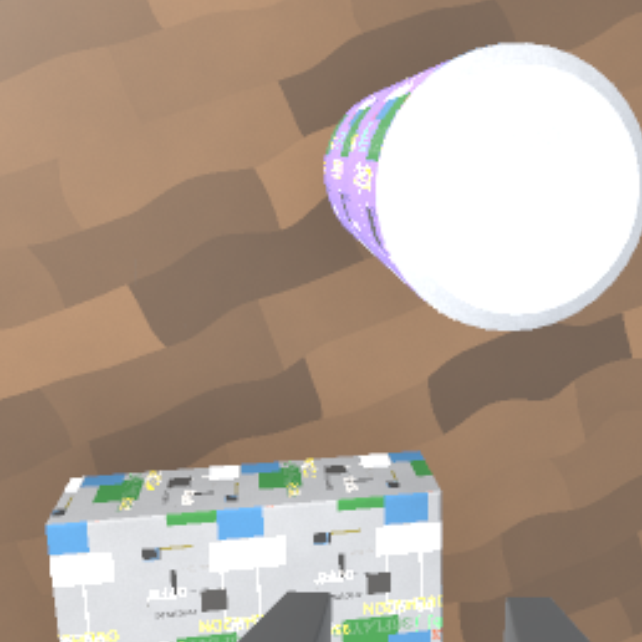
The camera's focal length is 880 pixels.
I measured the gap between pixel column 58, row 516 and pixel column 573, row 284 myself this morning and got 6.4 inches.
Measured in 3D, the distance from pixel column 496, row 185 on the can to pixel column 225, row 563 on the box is 5.8 inches.
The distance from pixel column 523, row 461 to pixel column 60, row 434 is 5.8 inches.
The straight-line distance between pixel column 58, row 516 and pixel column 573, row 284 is 6.4 inches.
